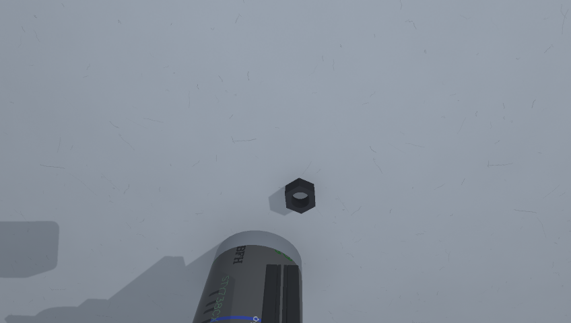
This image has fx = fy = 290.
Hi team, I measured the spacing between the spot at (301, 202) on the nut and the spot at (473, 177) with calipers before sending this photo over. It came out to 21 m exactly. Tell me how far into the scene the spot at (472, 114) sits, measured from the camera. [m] Around 0.165 m
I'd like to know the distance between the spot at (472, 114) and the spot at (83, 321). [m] Around 0.368 m
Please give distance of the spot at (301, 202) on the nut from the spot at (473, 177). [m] That 21 m doesn't fit this picture. I'd estimate 0.112 m.
